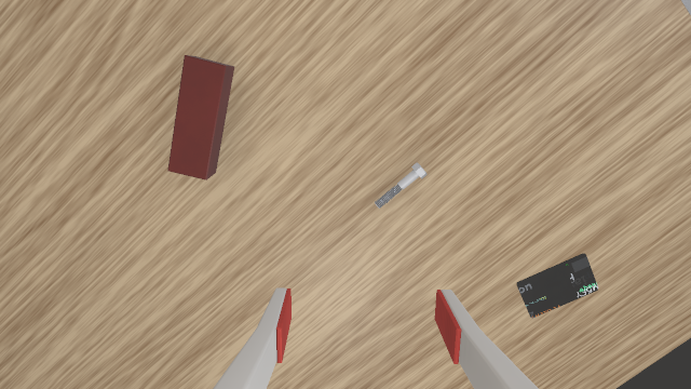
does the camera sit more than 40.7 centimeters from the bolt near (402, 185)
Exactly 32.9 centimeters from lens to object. nope
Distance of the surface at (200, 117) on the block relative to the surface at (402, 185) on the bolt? ~15.8 centimeters
